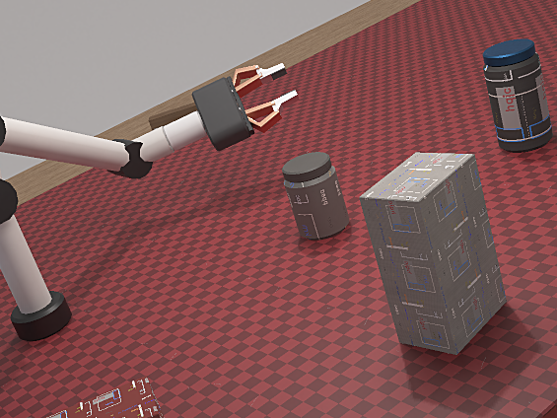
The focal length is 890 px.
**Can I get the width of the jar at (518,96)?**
Edge to edge, the jar at (518,96) spans 7 centimeters.

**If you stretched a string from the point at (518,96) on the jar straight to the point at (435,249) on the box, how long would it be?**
From the point at (518,96) on the jar to the point at (435,249) on the box it is 45.5 centimeters.

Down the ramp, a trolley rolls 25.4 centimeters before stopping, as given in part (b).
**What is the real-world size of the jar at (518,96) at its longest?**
The longest visible dimension of the jar at (518,96) is 15.1 centimeters.

